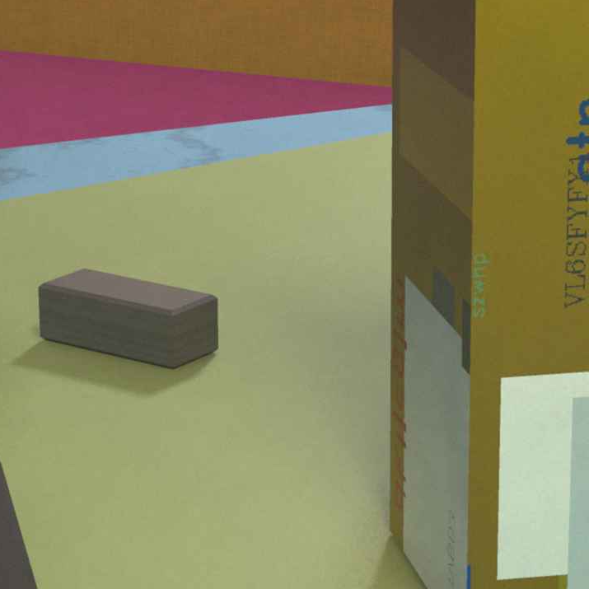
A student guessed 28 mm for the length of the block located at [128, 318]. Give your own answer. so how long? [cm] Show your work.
Depth ≈ 67.0 cm
Edge pixels: (38, 300), (218, 337)
Size in pixels = sqrt((218 - 38)^2 + (337 - 300)^2) = 184 px
Focal length ≈ 2540 px
Actual size = depth * size in pixels / focal length = 67.0 * 184 / 2540 = 4.9 cm
